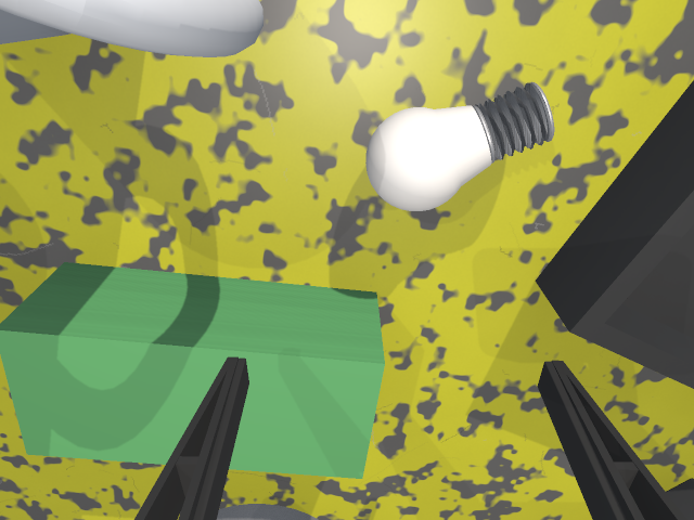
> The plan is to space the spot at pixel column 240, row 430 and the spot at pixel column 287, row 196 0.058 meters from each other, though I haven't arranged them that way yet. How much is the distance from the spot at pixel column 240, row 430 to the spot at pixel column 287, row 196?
I'd say 0.074 meters.
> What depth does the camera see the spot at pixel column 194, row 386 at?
Roughly 0.145 meters.
